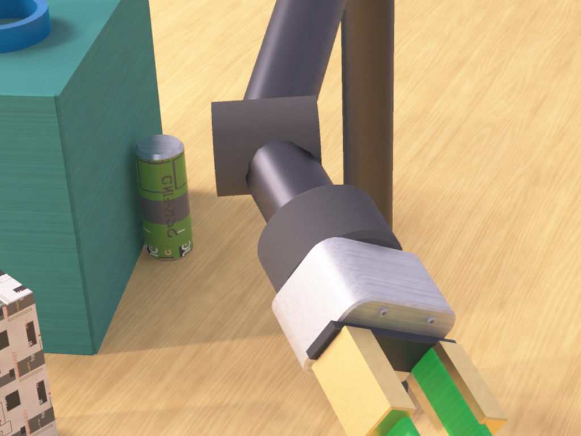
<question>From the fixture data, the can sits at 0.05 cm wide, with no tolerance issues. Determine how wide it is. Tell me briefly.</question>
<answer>It looks closer to 0.05 m, so I'd double-check that 0.05 cm.</answer>
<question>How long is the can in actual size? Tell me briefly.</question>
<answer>Approximately 0.14 m.</answer>
